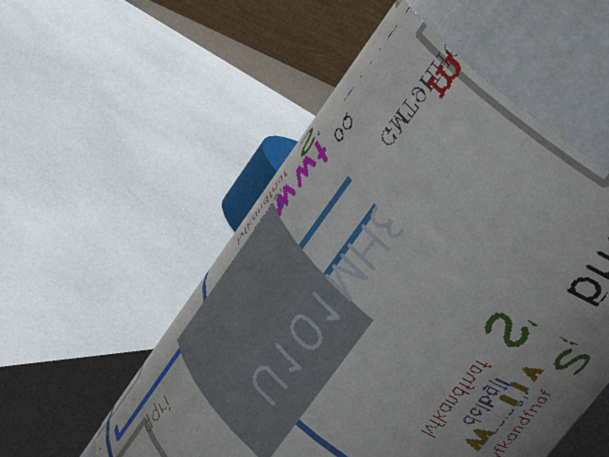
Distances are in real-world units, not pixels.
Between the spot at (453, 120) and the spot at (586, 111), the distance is 1.5 centimeters.
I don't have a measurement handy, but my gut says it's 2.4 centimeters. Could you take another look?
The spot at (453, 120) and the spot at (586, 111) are 1.5 centimeters apart.
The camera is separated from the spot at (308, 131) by 17.9 centimeters.
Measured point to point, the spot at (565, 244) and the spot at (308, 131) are 3.8 centimeters apart.
